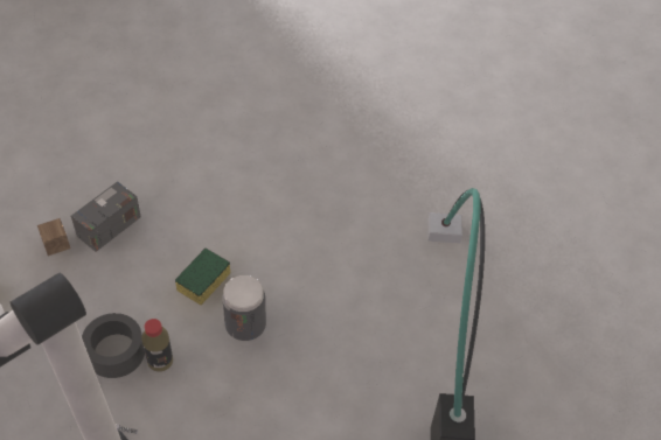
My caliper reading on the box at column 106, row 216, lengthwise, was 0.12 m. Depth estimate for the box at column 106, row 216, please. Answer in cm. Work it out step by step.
Real size ≈ 12.0 cm (from the question)
Edge pixels: (78, 237), (134, 195)
Size in the image = √((134 − 78)² + (237 − 195)²) = 70 px
Focal length ≈ 950 px
Distance = focal length × real size ÷ size in the image = 950 × 12.0 ÷ 70 = 162.9 cm
